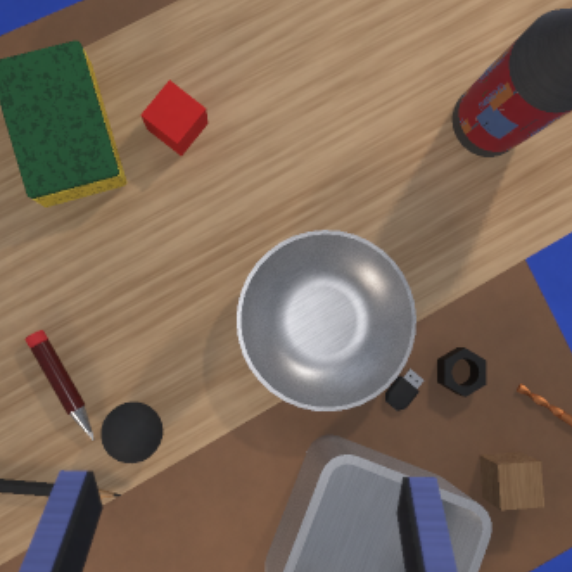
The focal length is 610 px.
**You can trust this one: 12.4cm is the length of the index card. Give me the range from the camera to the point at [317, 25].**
48.4cm

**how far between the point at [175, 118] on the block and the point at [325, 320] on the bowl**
18.4cm

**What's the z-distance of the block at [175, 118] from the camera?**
43.6cm

